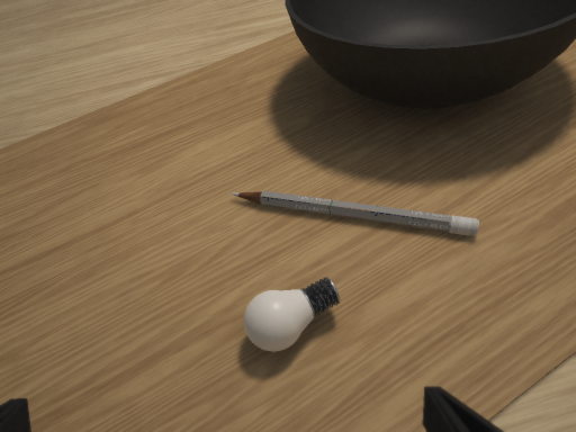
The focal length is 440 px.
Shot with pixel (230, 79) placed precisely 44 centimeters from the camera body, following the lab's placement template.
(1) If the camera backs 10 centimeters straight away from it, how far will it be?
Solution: 54 centimeters
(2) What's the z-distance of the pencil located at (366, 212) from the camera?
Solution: roughly 27.4 centimeters
